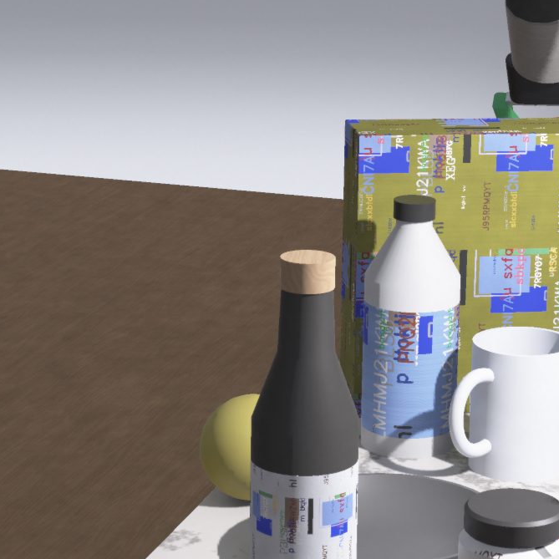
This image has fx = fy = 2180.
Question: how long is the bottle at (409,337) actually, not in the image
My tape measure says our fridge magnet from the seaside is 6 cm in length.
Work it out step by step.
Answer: Depth ≈ 155.0 cm
Edges: (407, 458), (414, 195)
Size in the image = sqrt((414 - 407)^2 + (458 - 195)^2) = 263 px
Physical size = depth * size in the image / focal length = 155.0 * 263 / 2180 = 18.7 cm
